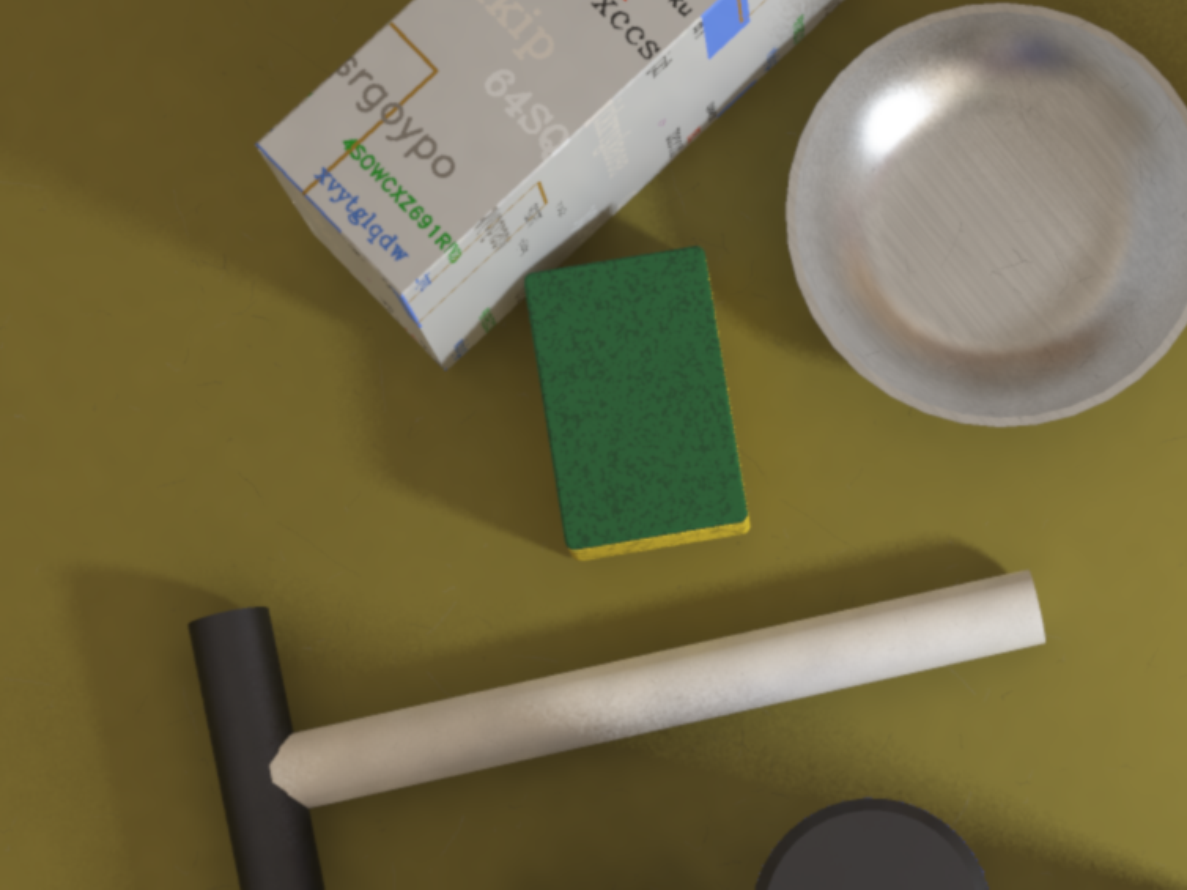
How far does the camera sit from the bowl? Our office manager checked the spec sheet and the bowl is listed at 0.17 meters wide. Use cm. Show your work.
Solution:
Real span = 17.0 cm (from the question)
Edge pixels: (850, 64), (1152, 366)
Span in pixels = √((1152 − 850)² + (366 − 64)²) = 427 px
Focal length ≈ 4430 px
Distance = focal length × real span ÷ span in pixels = 4430 × 17.0 ÷ 427 = 176.4 cm
